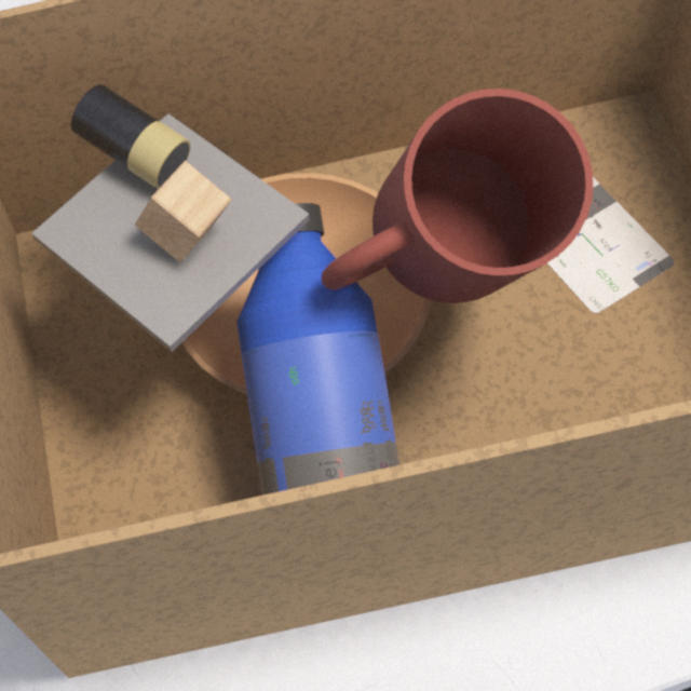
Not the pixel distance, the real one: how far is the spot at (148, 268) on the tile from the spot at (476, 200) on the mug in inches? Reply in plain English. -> Around 6.2 in, point to point.
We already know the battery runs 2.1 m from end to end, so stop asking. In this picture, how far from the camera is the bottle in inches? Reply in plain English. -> That's 21 in.
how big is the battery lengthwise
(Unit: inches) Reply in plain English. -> It looks closer to 2.1 in, so I'd double-check that 2.1 m.
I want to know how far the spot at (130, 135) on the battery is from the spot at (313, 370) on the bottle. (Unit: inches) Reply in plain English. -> Estimated: 5.2 in.
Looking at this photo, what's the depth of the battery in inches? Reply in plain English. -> Its depth is about 21.5 in.
